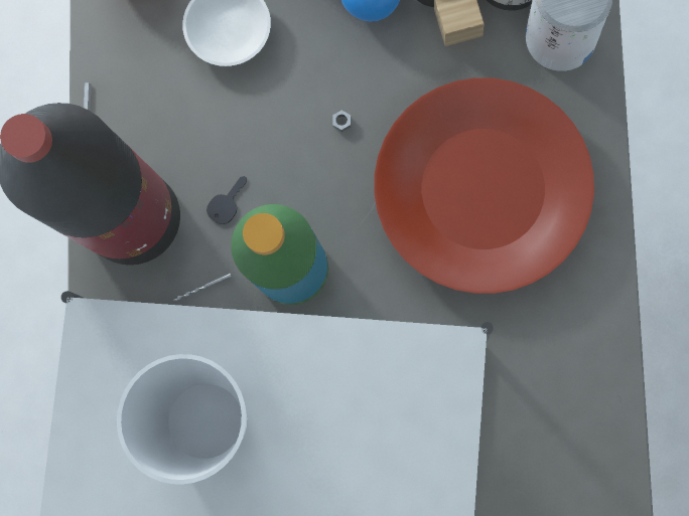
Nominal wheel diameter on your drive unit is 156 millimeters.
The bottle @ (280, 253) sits 990 millimeters from the camera.
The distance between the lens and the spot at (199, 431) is 963 millimeters.
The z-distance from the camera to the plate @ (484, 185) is 1156 millimeters.
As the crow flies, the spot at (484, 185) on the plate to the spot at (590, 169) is 98 millimeters.
